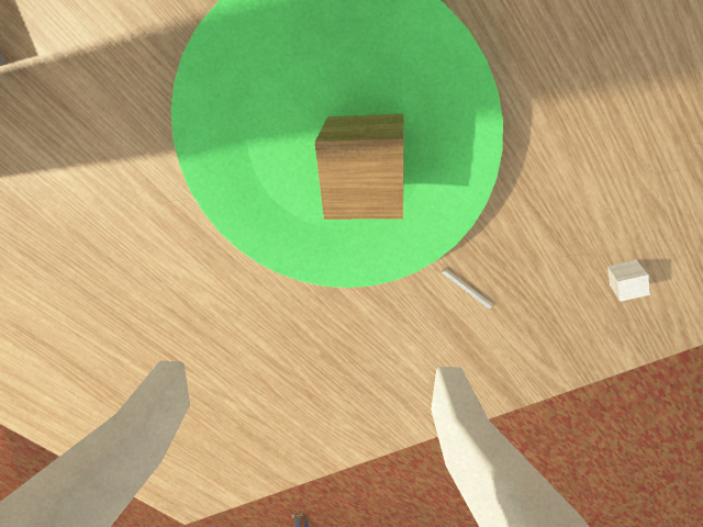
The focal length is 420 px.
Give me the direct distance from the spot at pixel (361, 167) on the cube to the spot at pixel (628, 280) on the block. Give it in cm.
Estimated: 25.3 cm.
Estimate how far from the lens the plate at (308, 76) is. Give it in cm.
I'd say 31.1 cm.
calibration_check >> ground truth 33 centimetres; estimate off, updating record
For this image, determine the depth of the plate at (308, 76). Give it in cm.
33 cm from the camera.
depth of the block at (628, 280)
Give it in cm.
That's 38.2 cm.
